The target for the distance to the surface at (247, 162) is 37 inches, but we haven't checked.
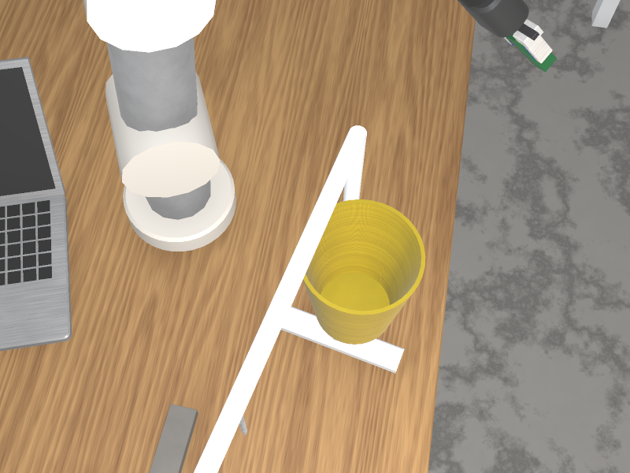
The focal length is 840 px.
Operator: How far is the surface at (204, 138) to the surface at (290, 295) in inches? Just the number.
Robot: 15.2
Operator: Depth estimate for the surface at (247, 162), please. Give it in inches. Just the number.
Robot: 44.7
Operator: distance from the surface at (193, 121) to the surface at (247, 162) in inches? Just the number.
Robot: 9.3
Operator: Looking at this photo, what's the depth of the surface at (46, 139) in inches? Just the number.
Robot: 41.5
